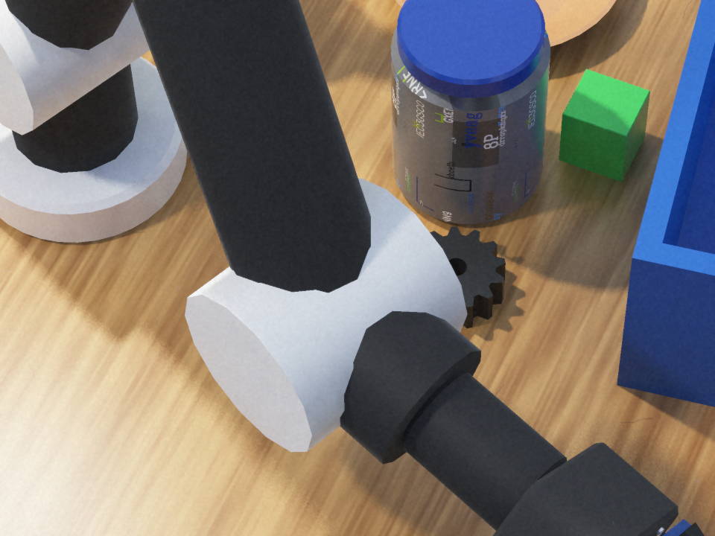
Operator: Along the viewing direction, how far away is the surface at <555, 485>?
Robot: 115.7 cm
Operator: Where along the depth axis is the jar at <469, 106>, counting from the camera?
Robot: 133.4 cm
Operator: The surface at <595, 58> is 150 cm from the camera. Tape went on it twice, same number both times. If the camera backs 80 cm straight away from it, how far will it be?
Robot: 230 cm
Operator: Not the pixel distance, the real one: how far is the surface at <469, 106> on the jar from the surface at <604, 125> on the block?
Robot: 10.9 cm
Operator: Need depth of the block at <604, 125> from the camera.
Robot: 141.6 cm
